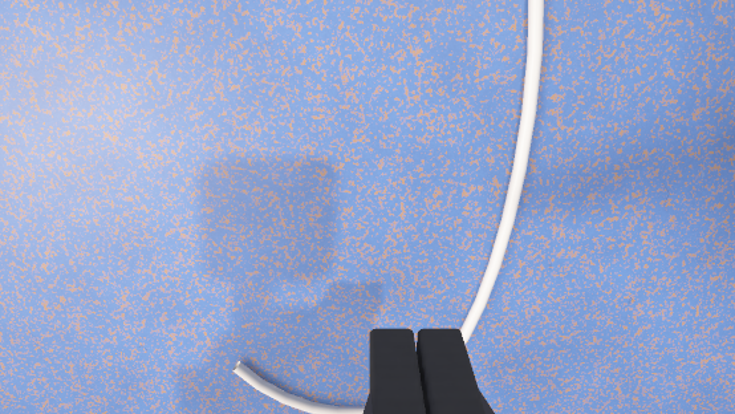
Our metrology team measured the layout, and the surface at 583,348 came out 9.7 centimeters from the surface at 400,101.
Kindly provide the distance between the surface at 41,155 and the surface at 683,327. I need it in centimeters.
19.5 centimeters
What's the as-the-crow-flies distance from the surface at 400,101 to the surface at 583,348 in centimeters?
9.7 centimeters
